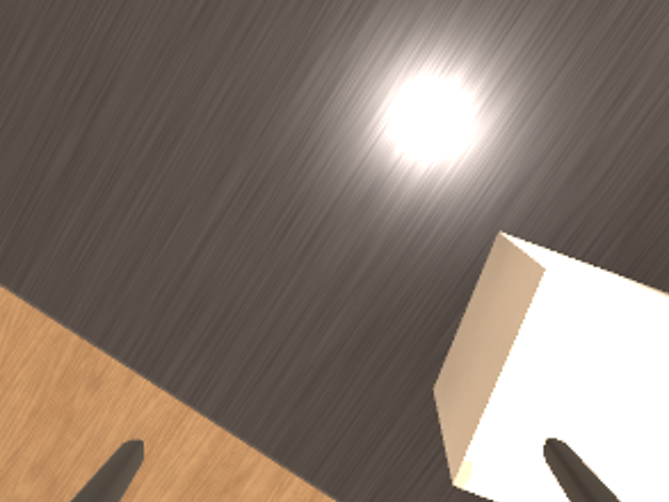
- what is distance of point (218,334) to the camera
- 16cm
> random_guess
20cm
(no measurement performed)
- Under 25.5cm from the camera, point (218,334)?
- yep
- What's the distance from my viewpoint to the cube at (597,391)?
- 11cm
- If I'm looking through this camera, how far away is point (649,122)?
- 14.2cm
